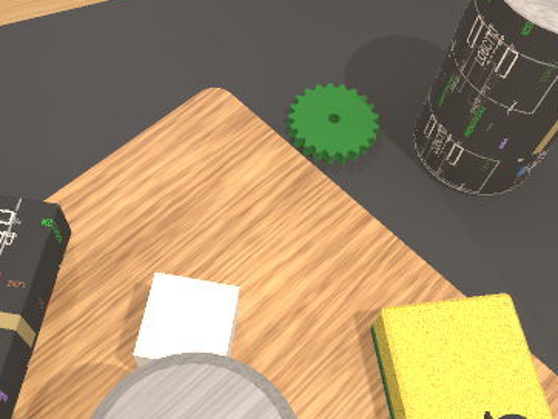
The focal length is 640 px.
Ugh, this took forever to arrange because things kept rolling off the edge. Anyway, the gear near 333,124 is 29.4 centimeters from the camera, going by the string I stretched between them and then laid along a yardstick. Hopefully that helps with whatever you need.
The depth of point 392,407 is 23.6 centimeters.
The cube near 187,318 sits 21.9 centimeters from the camera.
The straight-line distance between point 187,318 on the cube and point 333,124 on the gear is 12.1 centimeters.
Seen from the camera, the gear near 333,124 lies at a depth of 29.4 centimeters.
